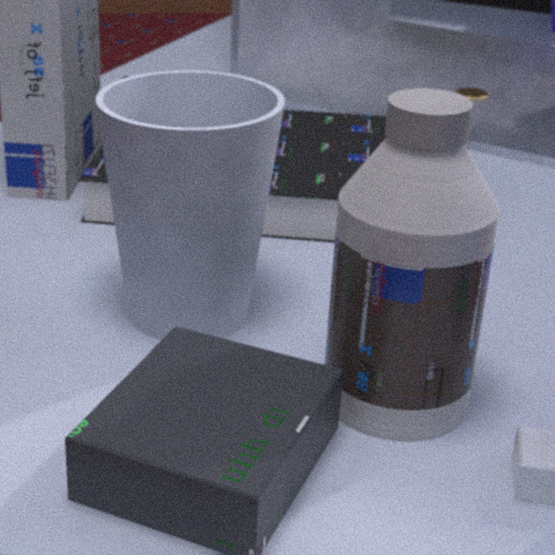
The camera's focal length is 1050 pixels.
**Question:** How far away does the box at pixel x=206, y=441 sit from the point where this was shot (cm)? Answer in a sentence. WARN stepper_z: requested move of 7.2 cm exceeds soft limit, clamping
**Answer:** Relative to the camera, the box at pixel x=206, y=441 sits at a depth of 36.3 centimetres.

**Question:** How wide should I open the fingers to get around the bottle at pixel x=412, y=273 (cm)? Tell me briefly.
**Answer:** The bottle at pixel x=412, y=273 has a width of 5.7 centimetres.

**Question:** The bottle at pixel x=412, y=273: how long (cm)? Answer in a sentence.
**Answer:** The span of the bottle at pixel x=412, y=273 along its longest direction is 13.6 centimetres.

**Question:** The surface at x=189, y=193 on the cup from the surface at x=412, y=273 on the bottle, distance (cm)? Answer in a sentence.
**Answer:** Between the surface at x=189, y=193 on the cup and the surface at x=412, y=273 on the bottle, the distance is 10.2 centimetres.

